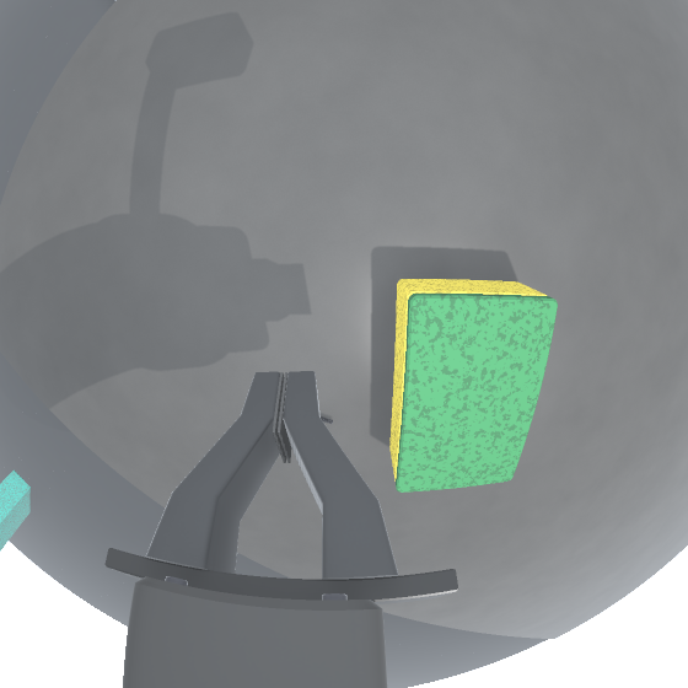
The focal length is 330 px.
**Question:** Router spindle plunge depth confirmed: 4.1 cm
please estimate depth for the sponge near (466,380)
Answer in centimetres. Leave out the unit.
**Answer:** 13.9

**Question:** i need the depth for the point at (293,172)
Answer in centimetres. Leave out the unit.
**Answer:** 14.3

